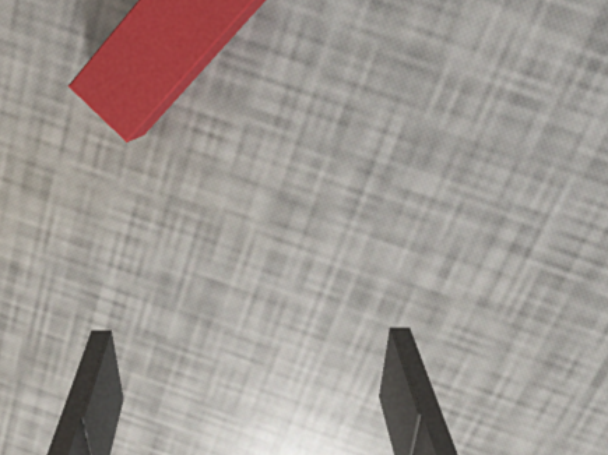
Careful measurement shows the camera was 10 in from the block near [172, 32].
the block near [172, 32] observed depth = 10 in.
